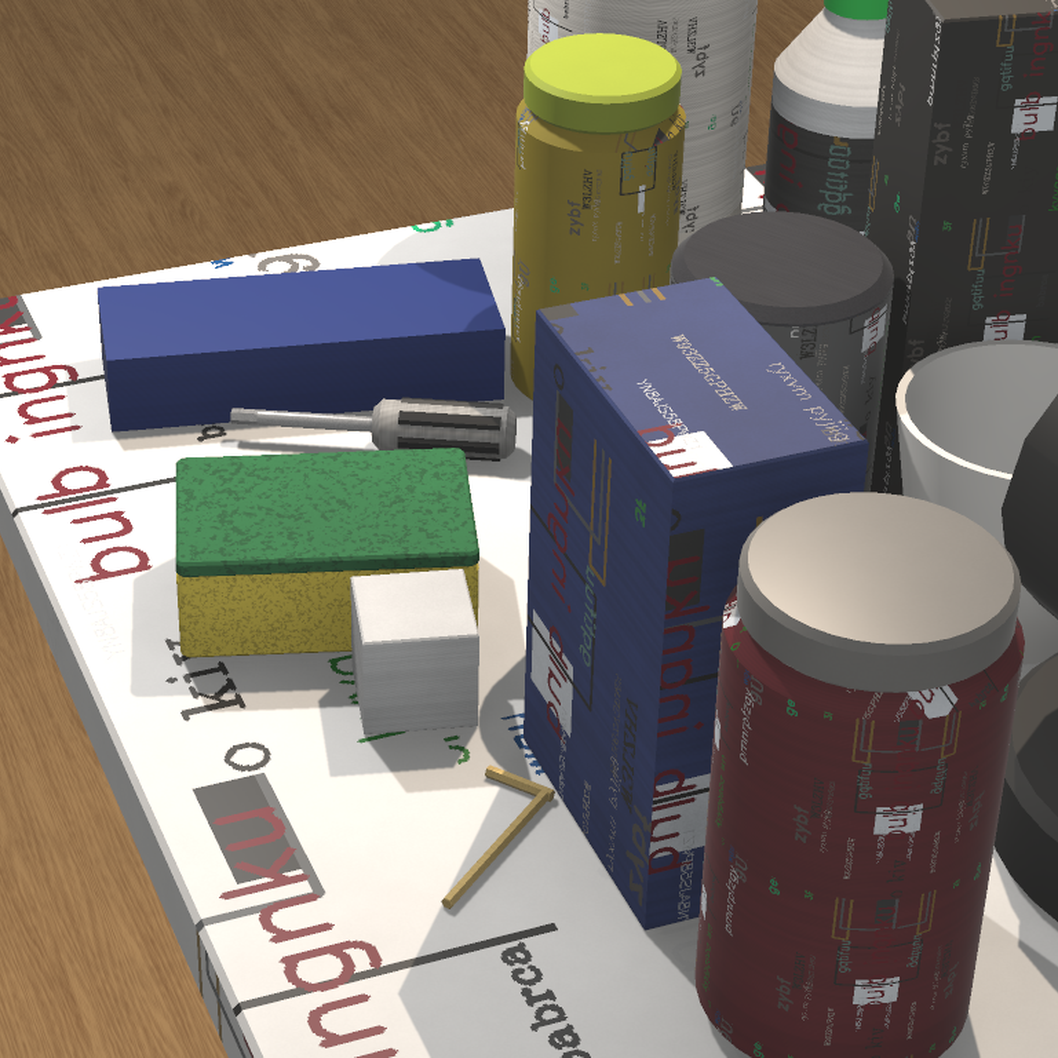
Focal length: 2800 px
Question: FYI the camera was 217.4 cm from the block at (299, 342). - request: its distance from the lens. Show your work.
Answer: Depth ~ 217.4 cm, as given
Answer: 217.4 cm
